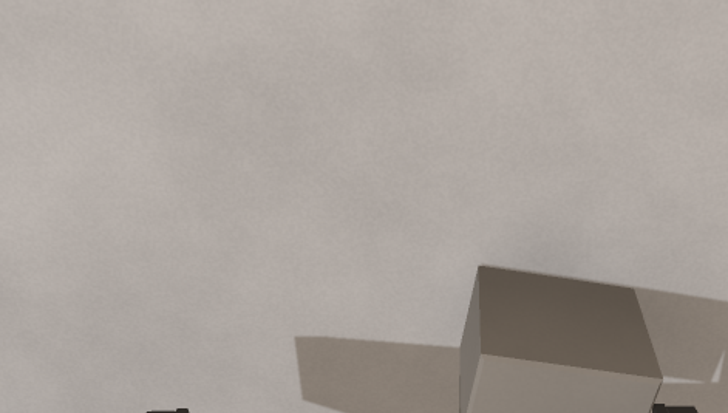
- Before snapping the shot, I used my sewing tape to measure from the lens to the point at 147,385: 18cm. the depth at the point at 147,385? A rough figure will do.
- 18cm
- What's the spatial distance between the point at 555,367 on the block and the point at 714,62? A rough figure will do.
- 6cm
